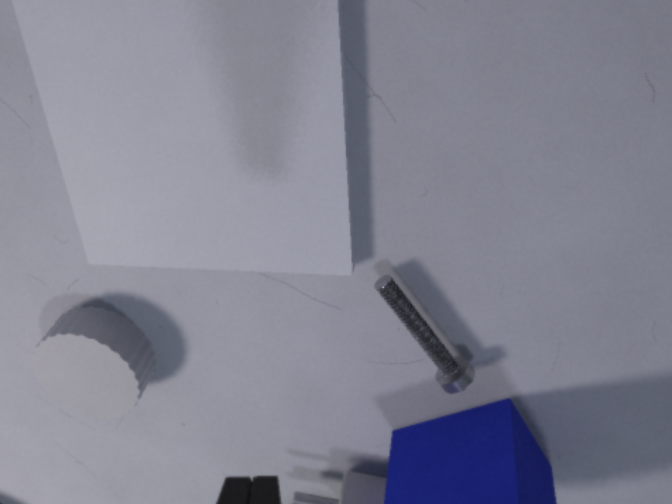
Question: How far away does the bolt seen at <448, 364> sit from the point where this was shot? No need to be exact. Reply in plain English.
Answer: Relative to the camera, the bolt seen at <448, 364> sits at a depth of 21 centimetres.

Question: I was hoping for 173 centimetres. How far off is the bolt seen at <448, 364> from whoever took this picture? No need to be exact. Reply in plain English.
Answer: The distance from the camera to the bolt seen at <448, 364> is 21 centimetres.

